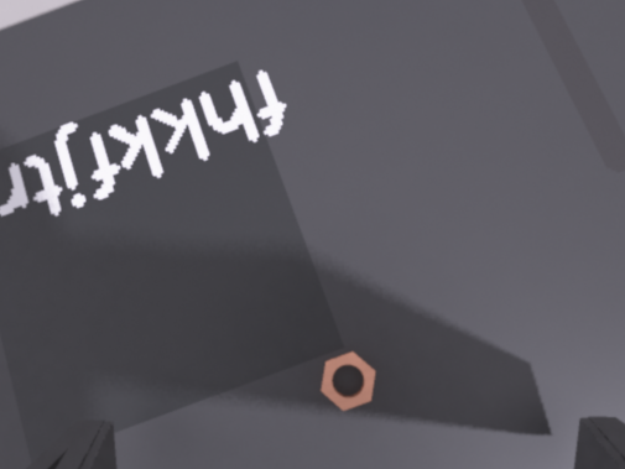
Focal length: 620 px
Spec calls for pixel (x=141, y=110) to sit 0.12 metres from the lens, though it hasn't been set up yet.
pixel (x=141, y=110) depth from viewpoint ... 0.137 metres
